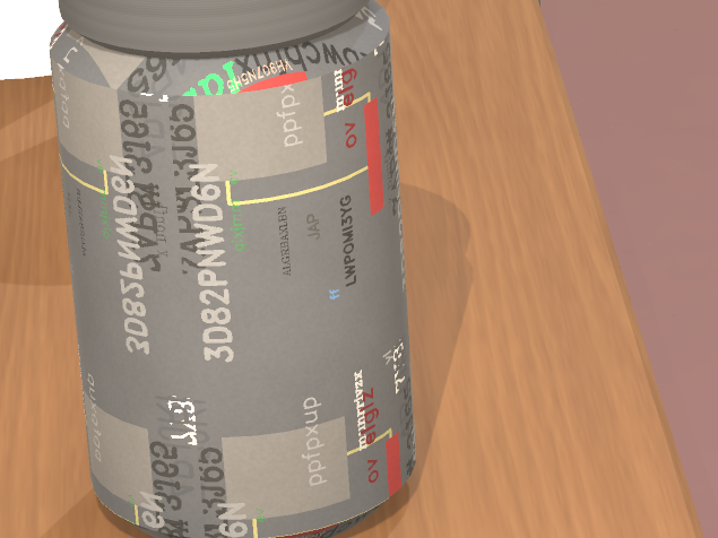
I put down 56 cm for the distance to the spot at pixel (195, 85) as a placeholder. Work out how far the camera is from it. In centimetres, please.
roughly 67.6 cm
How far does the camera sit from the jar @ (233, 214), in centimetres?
roughly 68.4 cm
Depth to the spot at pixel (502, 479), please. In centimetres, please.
roughly 73.8 cm
